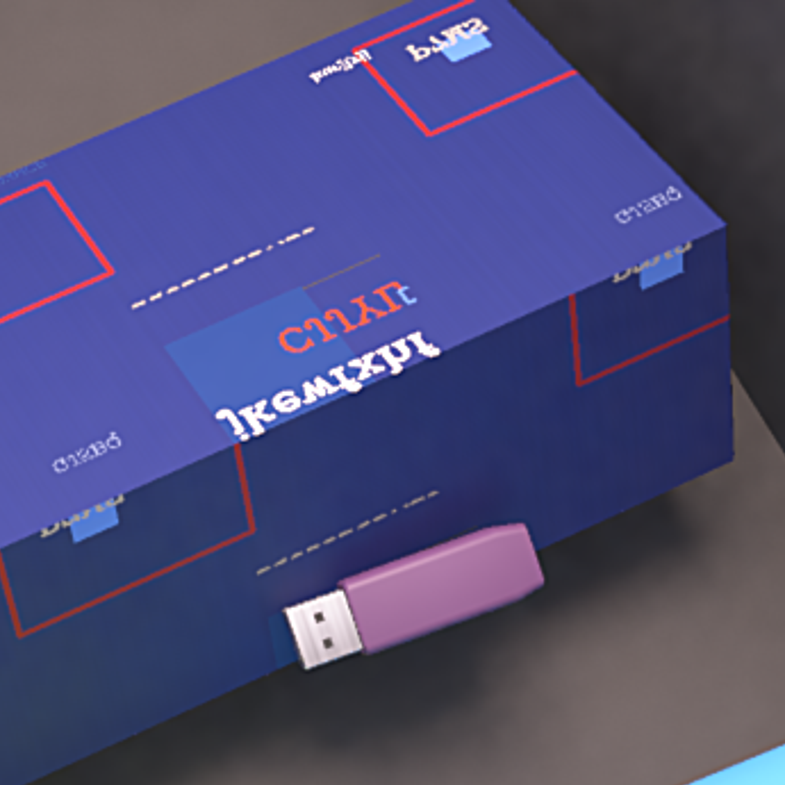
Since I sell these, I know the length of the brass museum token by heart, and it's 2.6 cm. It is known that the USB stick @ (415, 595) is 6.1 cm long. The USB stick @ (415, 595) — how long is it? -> You said it's 6.1 cm.
